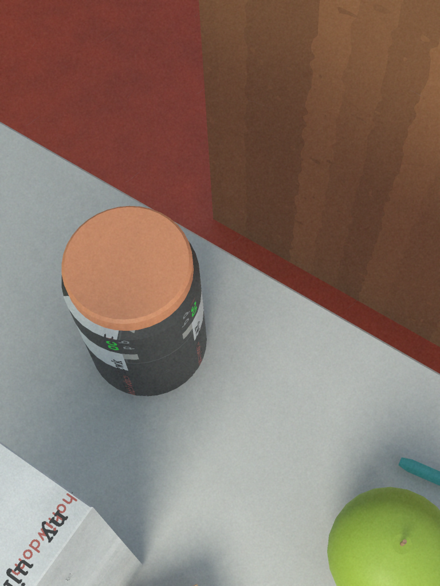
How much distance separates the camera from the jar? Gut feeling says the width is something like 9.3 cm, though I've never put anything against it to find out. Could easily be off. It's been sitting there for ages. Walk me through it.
Real size ≈ 8.3 cm
Endpoints: (78, 328), (199, 272)
Size in pixels = √((199 − 78)² + (328 − 272)²) = 133 px
Focal length ≈ 870 px
Distance = focal length × real size / size in pixels = 870 × 8.3 / 133 = 54.3 cm
